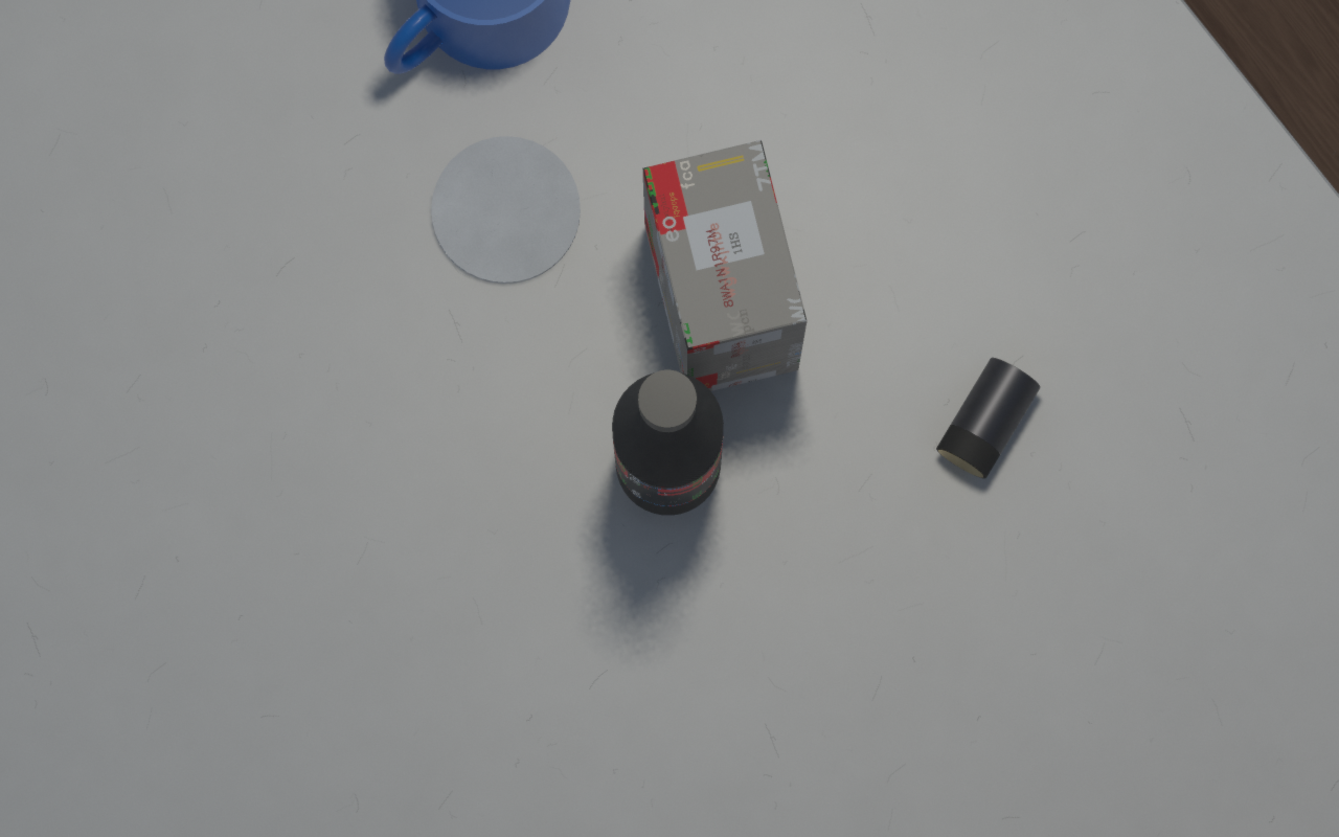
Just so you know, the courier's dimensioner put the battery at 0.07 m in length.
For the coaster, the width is 0.09 m.
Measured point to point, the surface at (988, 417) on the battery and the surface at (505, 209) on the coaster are 0.32 m apart.
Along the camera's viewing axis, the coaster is 2.57 m out.
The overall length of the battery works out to 0.07 m.
